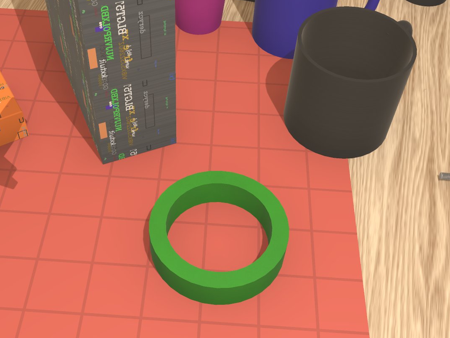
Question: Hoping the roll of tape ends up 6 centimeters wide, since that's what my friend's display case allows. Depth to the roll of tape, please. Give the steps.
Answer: True size ≈ 9.8 cm
Edges: (149, 237), (288, 237)
Apparent size = 288 - 149 = 139 px
Focal length ≈ 610 px
Depth = focal length * true size / apparent size = 610 * 9.8 / 139 = 43.0 cm
